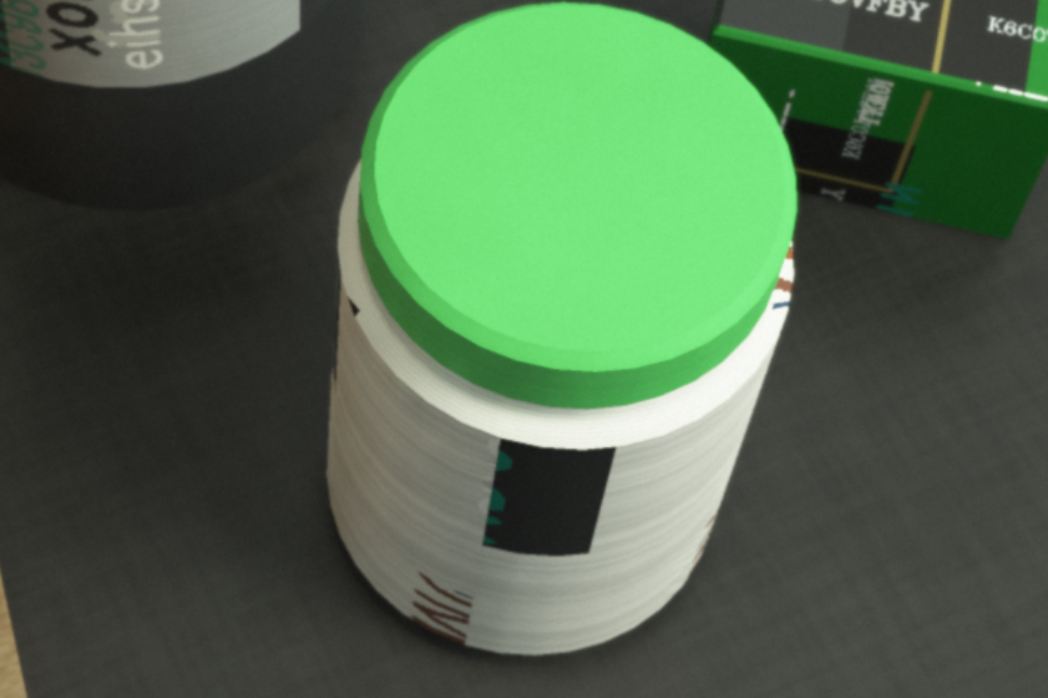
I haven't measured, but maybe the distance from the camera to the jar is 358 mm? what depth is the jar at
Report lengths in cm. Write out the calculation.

True size: about 6.4 cm
Edge pixels: (335, 315), (775, 342)
Apparent size = sqrt((775 - 335)^2 + (342 - 315)^2) = 441 px
Focal length: about 2580 px
Distance = focal length * true size / apparent size = 2580 * 6.4 / 441 = 37.4 cm
